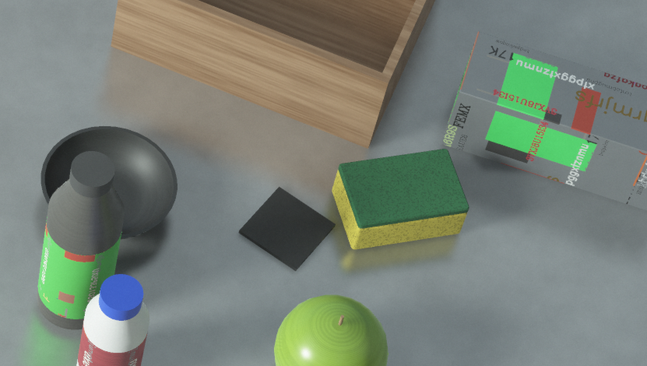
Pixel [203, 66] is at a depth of 6.4 feet.
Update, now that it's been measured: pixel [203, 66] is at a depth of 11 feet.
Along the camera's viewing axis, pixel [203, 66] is 11 feet out.
